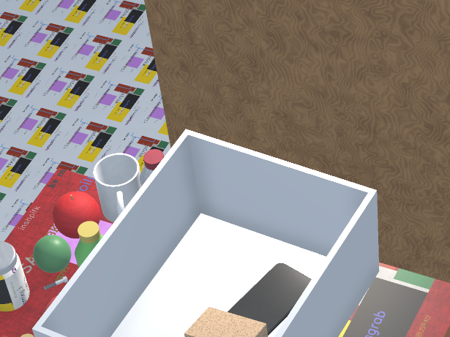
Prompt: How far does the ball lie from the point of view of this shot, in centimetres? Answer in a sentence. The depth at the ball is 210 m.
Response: 210 m can't be right. It looks like about 214 centimetres.

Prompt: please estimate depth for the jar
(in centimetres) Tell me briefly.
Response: Roughly 208 centimetres.

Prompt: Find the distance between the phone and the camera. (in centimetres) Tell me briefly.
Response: Depth: 208 centimetres.

